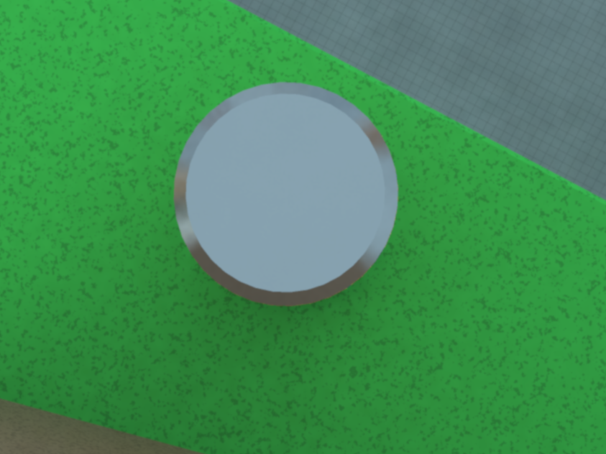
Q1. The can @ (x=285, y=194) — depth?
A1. 37.3 centimetres

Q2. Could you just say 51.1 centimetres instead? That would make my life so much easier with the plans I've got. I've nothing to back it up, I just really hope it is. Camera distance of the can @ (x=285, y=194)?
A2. 37.3 centimetres

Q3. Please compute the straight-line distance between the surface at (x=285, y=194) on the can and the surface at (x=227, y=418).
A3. 14.7 centimetres

